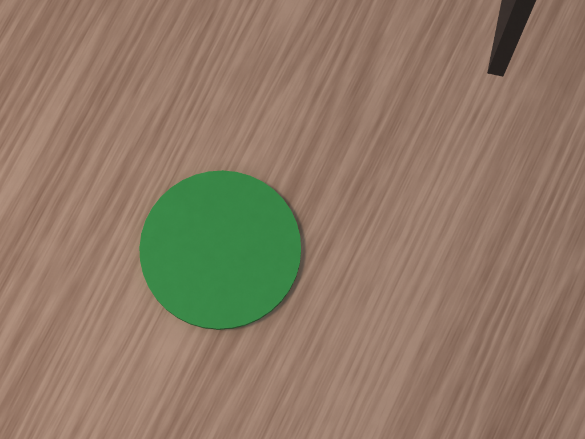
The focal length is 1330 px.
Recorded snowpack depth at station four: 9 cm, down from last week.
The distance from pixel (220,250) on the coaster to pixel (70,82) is 13 cm.
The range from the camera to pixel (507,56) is 62 cm.
